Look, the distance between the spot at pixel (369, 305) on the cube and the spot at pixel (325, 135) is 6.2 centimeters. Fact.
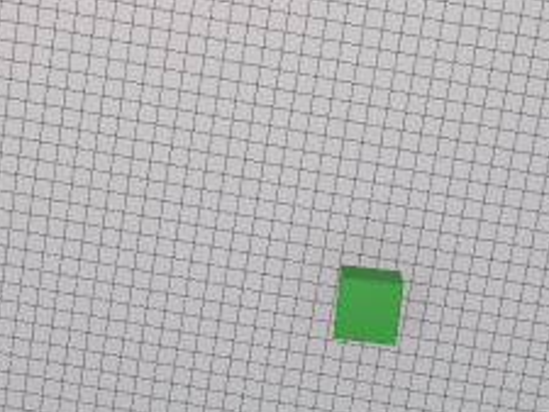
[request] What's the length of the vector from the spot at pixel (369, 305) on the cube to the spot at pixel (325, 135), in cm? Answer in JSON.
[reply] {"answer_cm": 6.2}
